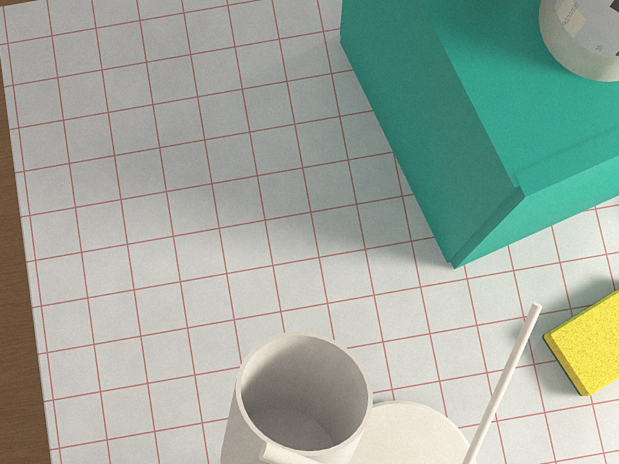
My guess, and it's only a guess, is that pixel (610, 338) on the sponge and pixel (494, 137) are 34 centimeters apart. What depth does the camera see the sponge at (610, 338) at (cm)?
92.1 centimeters
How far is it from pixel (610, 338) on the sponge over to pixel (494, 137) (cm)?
35.1 centimeters
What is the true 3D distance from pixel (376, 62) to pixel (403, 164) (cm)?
11.8 centimeters
